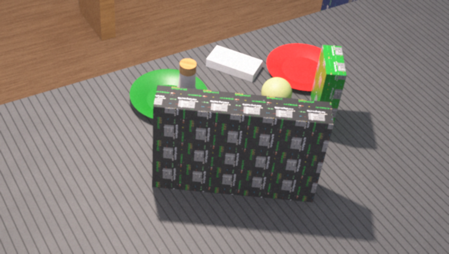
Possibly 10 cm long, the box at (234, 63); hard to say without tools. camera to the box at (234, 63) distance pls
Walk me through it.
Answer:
Real size ≈ 12.1 cm
Endpoints: (209, 55), (258, 71)
Apparent size = √((258 - 209)² + (71 - 55)²) = 52 px
Focal length ≈ 680 px
Depth = focal length × real size / apparent size = 680 × 12.1 / 52 = 158.2 cm
